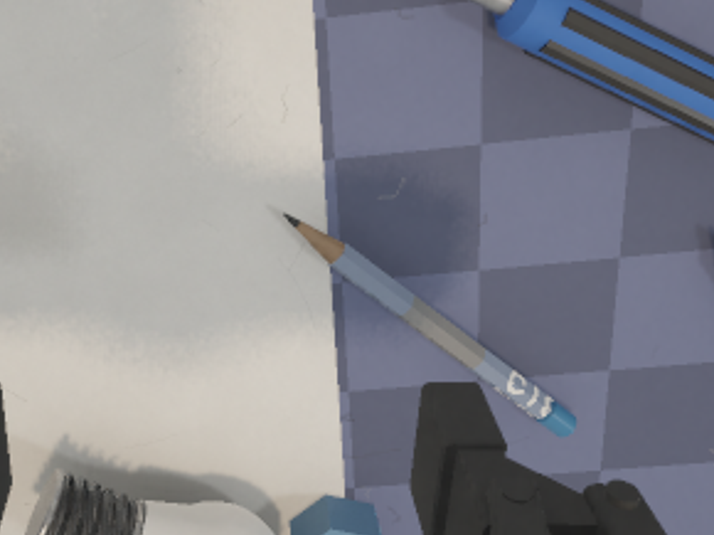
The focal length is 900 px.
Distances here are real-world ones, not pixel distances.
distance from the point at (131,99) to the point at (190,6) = 27 mm
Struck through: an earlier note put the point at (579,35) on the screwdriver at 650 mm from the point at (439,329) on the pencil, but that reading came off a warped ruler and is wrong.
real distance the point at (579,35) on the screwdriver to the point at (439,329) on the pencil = 82 mm
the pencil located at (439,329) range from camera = 241 mm
